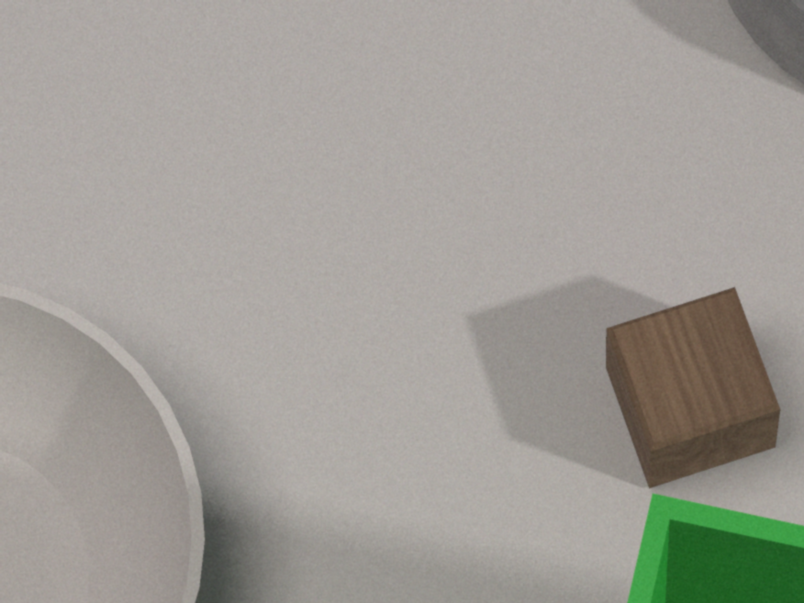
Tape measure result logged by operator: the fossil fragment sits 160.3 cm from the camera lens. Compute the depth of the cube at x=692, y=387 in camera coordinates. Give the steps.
Physical span ≈ 3.6 cm
Opposite edges: (622, 410), (763, 363)
Apparent span = √((763 − 622)² + (410 − 363)²) = 149 px
Focal length ≈ 4150 px
Distance from the camera = focal length × physical span ÷ apparent span = 4150 × 3.6 ÷ 149 = 100.3 cm
